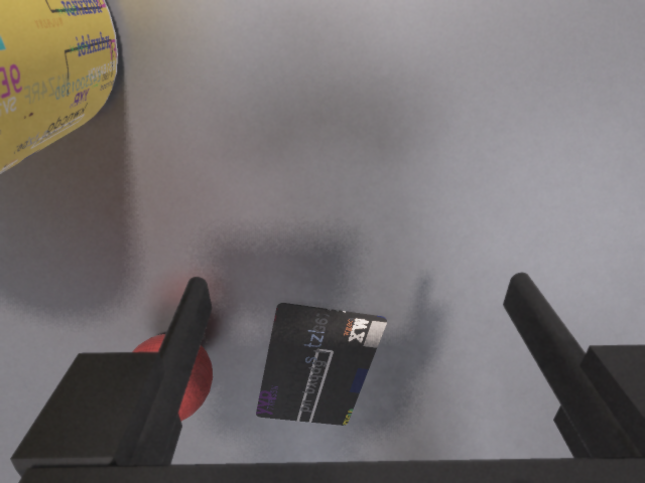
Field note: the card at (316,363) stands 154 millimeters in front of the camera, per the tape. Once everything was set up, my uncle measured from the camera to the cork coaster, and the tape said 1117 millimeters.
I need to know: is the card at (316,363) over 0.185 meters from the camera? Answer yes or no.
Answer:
no
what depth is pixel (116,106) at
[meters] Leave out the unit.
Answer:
0.103
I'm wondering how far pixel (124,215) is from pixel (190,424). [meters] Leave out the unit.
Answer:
0.1
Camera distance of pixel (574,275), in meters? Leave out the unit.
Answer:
0.136
